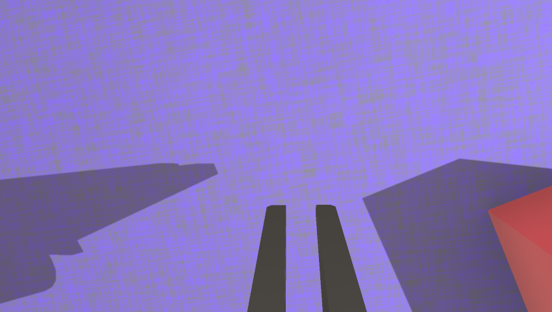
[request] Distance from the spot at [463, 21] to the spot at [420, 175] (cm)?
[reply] roughly 6.7 cm
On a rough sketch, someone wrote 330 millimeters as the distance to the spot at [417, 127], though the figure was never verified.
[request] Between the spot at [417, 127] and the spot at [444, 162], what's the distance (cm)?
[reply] roughly 2 cm
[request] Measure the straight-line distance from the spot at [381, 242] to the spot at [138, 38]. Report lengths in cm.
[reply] roughly 14.4 cm
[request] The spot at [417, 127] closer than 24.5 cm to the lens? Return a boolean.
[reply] true
